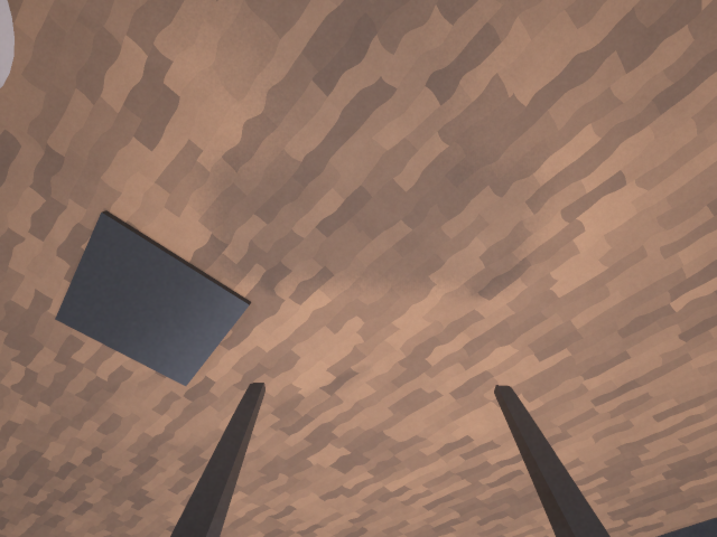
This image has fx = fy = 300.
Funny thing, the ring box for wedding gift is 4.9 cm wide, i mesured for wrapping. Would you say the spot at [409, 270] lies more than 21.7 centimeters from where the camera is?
no
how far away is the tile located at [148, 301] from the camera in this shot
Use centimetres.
Estimated at 18.6 centimeters.
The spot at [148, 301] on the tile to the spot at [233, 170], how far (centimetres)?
approx 10.3 centimeters
